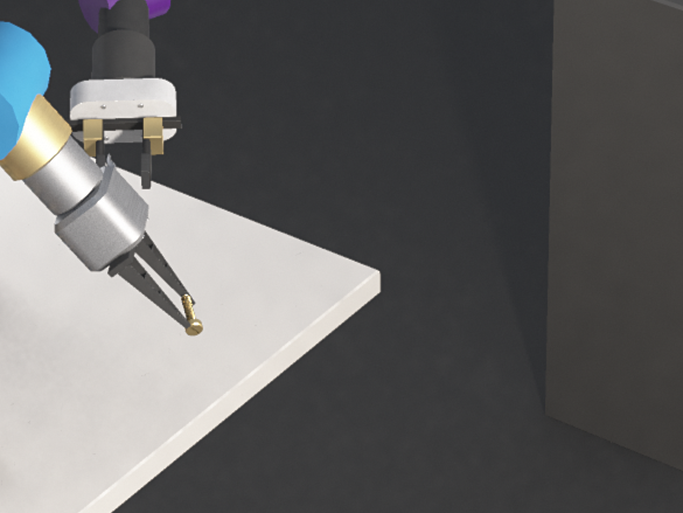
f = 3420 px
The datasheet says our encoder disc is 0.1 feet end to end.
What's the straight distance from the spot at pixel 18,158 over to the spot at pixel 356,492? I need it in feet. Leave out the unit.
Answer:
6.3
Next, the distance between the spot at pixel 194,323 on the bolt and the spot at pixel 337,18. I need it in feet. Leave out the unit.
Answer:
9.4
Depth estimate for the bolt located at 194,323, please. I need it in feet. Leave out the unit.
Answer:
9.4
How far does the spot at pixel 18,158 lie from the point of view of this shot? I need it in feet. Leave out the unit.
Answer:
9.1
